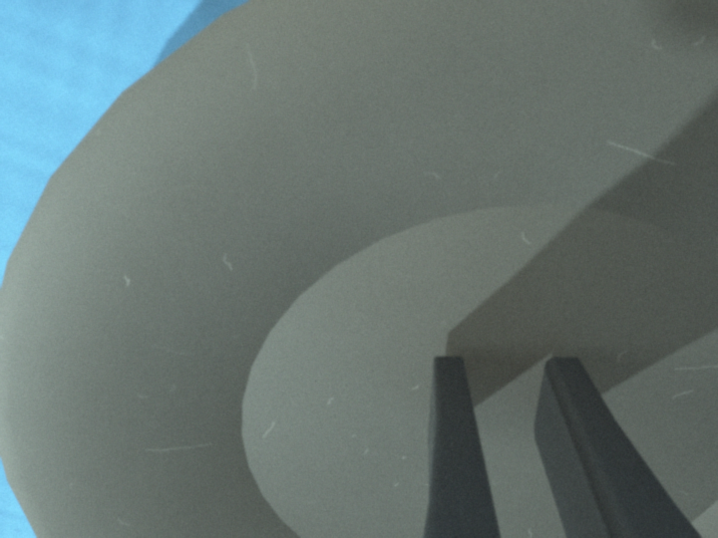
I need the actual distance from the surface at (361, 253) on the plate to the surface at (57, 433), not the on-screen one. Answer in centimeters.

5.4

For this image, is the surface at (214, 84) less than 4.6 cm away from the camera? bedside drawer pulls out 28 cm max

Nope.

